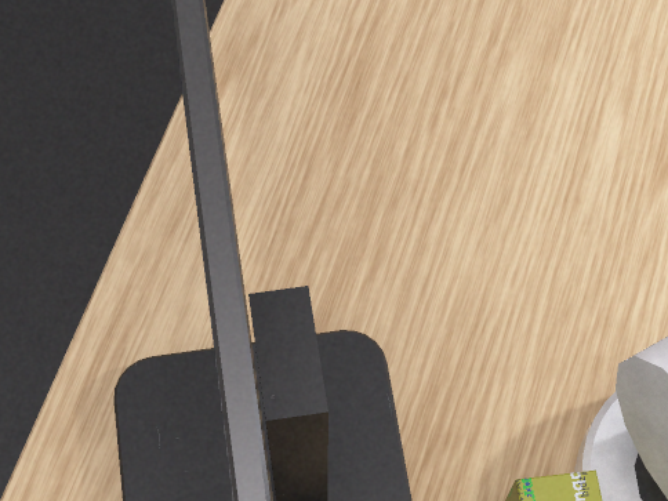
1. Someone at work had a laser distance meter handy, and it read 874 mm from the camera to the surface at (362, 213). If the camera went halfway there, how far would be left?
Going by the figure you gave, it's 437 mm.
